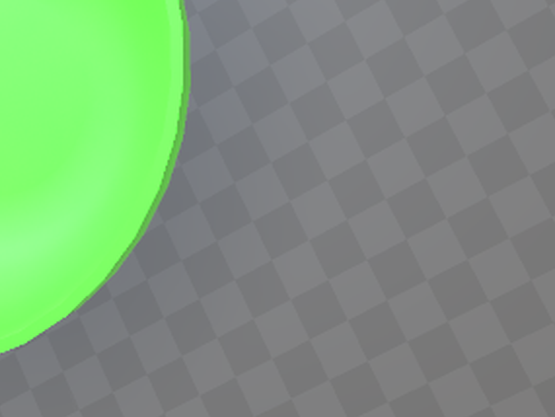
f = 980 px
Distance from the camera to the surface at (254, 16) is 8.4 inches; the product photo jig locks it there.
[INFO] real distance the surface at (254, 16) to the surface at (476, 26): 1.9 inches
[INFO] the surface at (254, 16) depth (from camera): 8.4 inches
